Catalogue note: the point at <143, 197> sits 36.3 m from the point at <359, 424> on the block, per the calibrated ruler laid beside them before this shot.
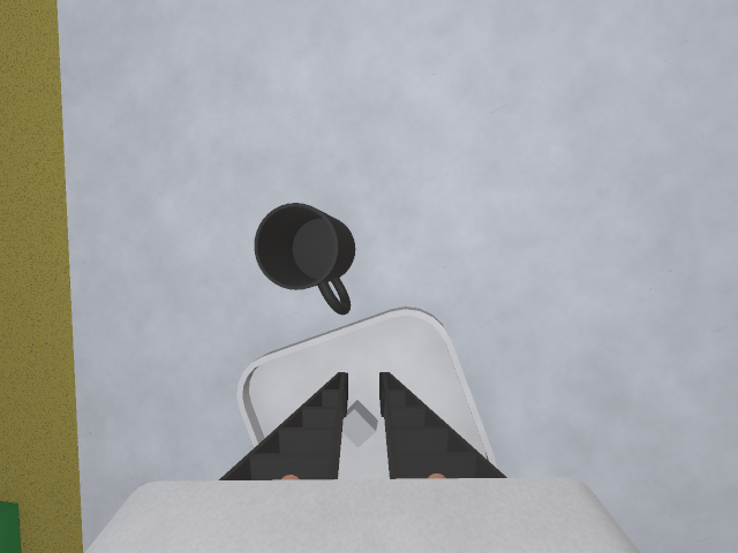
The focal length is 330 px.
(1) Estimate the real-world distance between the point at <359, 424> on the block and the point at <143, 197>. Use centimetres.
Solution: 36.3 m can't be right. It looks like about 36.3 centimetres.
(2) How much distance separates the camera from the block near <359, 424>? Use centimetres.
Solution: Approx. 34.6 centimetres.
